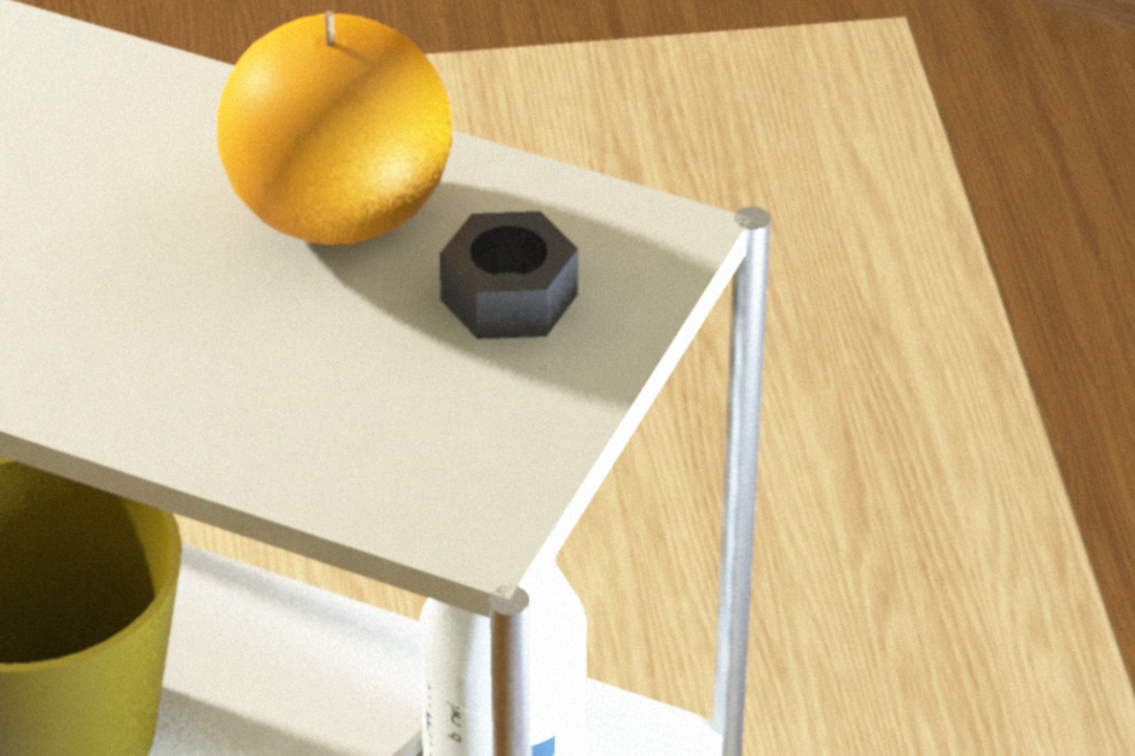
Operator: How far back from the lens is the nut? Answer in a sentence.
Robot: Measured from the camera, the nut is 97 cm away.
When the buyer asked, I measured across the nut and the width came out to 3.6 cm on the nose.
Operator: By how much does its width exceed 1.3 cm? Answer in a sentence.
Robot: That would be 2.3 cm.
